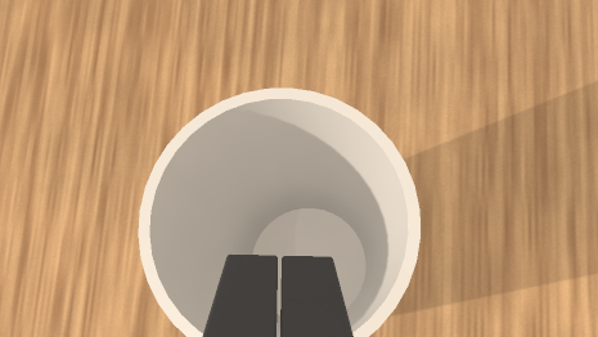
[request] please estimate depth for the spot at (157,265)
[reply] 19.1 centimeters
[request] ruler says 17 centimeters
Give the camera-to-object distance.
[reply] 17 centimeters
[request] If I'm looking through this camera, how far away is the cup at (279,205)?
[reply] 25.2 centimeters
